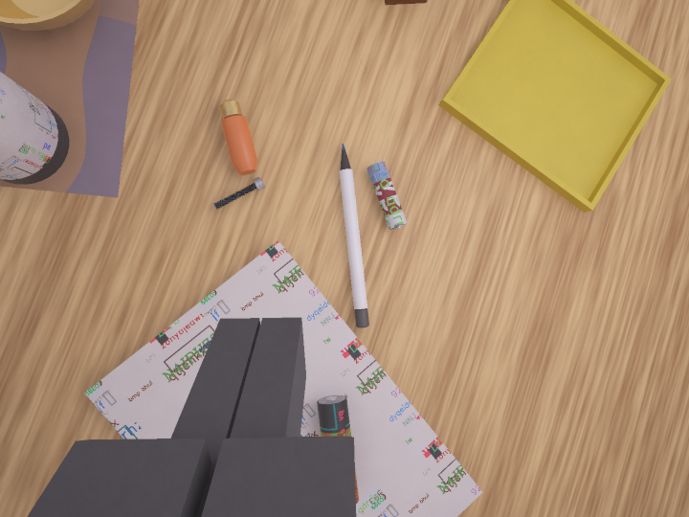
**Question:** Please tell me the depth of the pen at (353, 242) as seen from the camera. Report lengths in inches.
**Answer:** about 12 inches

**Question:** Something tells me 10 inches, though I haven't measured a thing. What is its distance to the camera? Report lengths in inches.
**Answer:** about 12 inches

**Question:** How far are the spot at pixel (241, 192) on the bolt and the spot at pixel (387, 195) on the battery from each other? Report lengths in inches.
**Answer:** about 4 inches

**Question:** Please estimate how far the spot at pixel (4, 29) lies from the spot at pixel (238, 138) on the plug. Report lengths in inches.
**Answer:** about 7 inches

